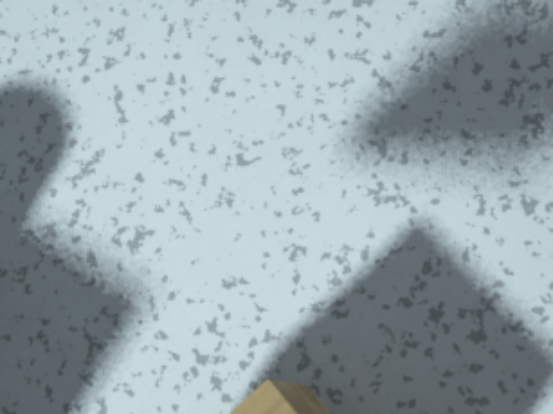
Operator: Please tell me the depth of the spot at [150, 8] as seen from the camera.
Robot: 9.1 in
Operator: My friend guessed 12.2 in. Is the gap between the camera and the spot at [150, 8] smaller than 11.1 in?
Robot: yep
